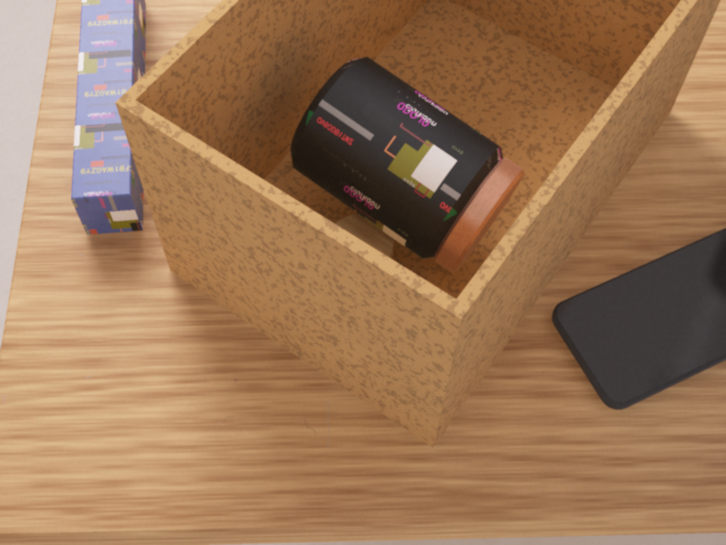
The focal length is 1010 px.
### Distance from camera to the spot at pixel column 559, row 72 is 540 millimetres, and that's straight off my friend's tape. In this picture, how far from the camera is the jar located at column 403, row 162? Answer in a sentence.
The camera sees the jar located at column 403, row 162 at a depth of 420 millimetres.

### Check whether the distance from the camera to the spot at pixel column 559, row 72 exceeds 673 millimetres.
No

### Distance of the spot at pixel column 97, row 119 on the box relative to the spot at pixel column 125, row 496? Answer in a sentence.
The vector from the spot at pixel column 97, row 119 on the box to the spot at pixel column 125, row 496 has a length of 180 millimetres.

